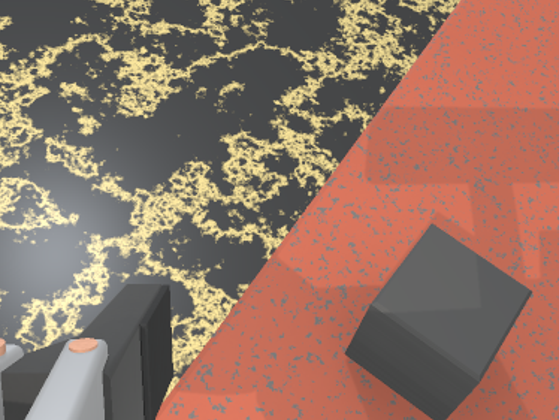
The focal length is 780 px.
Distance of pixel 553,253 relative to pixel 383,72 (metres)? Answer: The distance is about 1.29 meters.
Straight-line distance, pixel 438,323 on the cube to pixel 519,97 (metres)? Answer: approx 0.14 meters
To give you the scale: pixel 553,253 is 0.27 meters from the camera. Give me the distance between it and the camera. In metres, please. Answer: The stated value is 0.27 meters.
